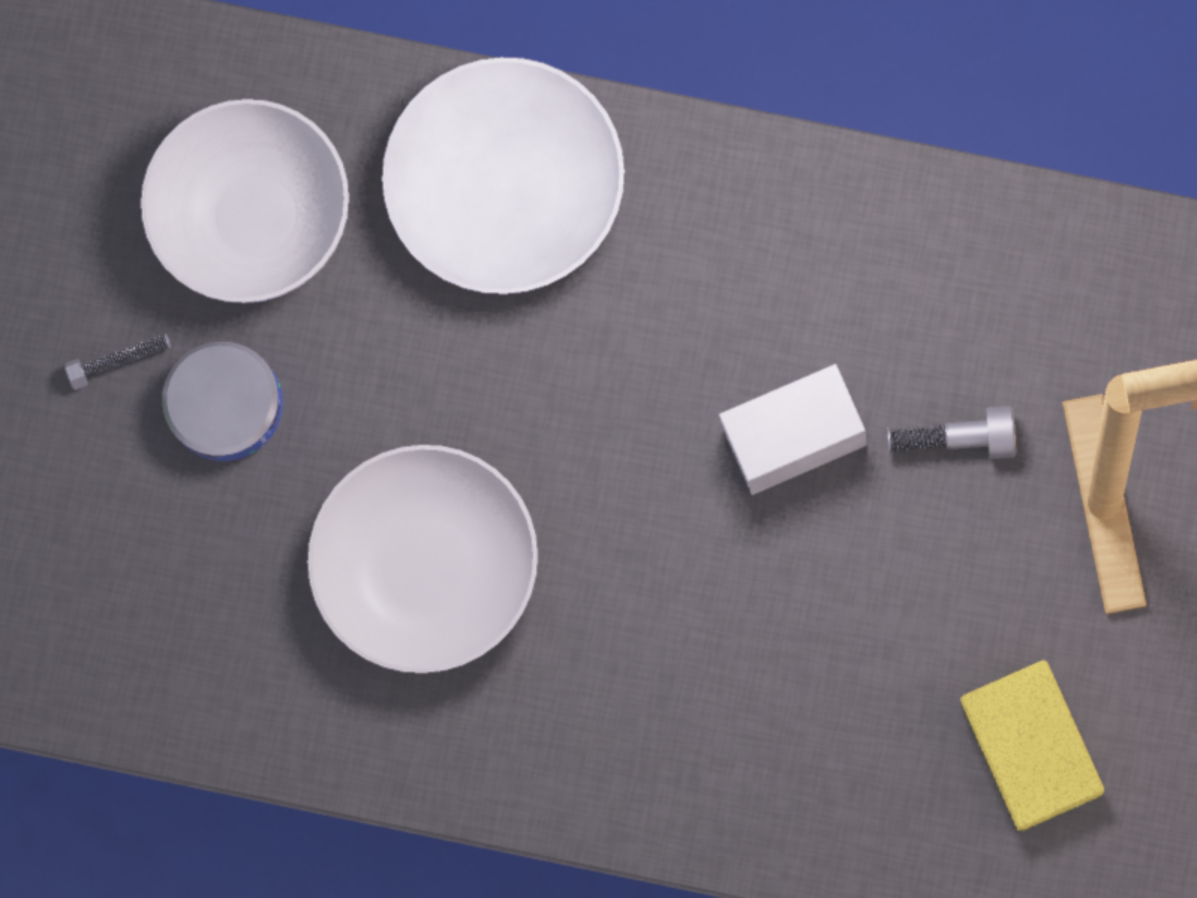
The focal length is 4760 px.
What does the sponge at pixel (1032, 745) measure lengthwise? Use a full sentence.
The overall length of the sponge at pixel (1032, 745) works out to 0.11 meters.
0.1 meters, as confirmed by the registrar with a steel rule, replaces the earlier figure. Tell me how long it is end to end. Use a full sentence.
The true length of the sponge at pixel (1032, 745), not its pixel size, is 0.1 meters.
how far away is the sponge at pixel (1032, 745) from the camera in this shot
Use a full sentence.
Seen from the camera, the sponge at pixel (1032, 745) lies at a depth of 3.25 meters.
